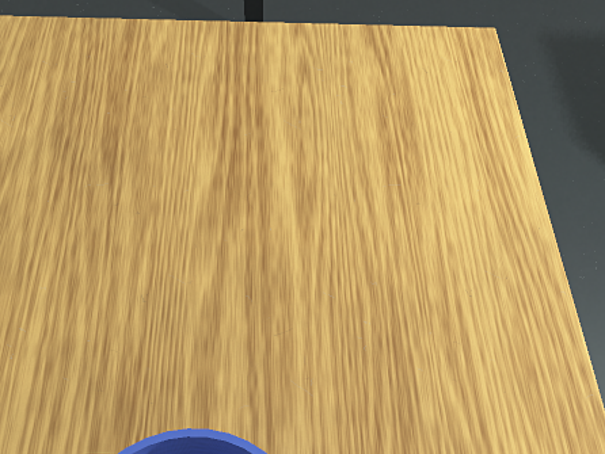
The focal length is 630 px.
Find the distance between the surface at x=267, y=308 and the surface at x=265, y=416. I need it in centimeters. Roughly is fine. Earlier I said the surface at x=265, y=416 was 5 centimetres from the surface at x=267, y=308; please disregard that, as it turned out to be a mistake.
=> 7
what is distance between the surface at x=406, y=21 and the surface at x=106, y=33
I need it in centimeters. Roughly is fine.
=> 142
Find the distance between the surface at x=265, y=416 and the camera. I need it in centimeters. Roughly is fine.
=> 34
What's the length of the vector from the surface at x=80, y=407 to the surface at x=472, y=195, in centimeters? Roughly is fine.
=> 28
